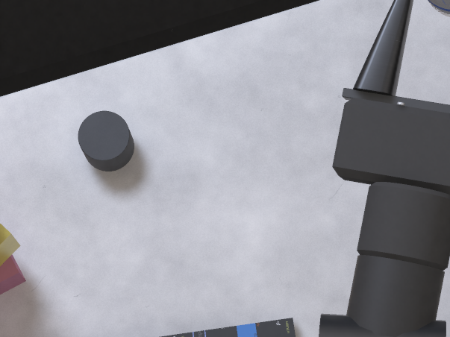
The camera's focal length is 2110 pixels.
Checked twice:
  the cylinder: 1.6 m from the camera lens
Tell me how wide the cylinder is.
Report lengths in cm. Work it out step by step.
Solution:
Distance: about 160.0 cm (your figure)
Opposite edges: (83, 152), (129, 129)
Apparent size = sqrt((129 - 83)^2 + (152 - 129)^2) = 51 px
True size = distance * apparent size / focal length = 160.0 * 51 / 2110 = 3.9 cm
